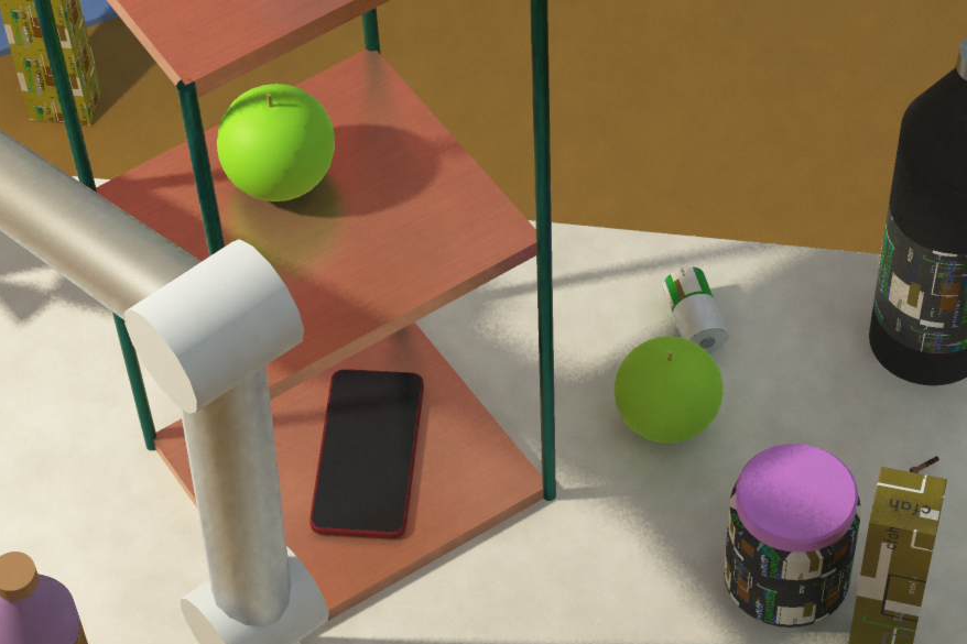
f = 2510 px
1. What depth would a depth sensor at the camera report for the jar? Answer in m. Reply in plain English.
Looks like 1.67 meters.
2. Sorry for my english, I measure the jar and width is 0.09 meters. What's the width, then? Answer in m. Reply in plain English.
0.09 meters
